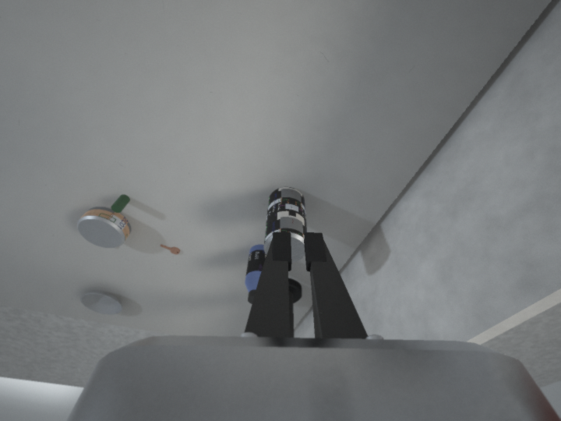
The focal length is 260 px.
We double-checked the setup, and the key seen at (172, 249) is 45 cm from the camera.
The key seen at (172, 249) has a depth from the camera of 45 cm.
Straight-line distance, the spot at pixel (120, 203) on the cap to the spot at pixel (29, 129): 13.2 cm.
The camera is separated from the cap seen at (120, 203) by 36.6 cm.
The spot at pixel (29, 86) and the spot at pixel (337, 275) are 39.5 cm apart.
